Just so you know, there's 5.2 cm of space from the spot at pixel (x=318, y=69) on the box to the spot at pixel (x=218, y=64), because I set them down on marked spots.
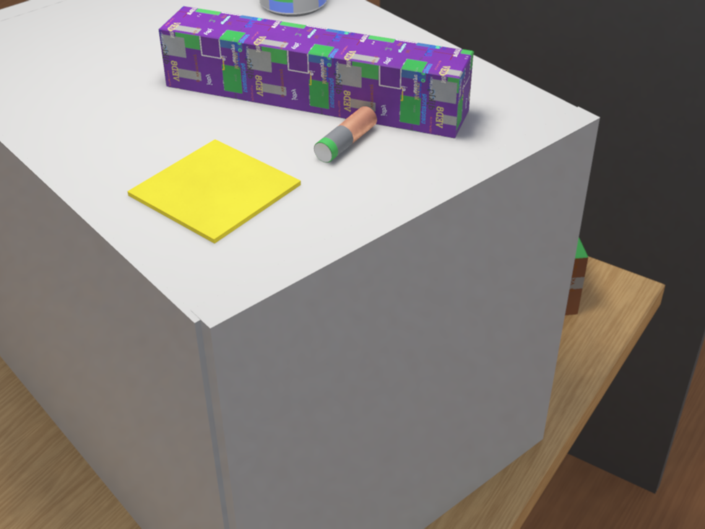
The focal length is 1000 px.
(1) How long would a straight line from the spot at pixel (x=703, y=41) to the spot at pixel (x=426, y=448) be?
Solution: I get 49.6 cm.
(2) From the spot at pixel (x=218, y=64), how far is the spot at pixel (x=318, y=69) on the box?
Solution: You said it's 5.2 cm.
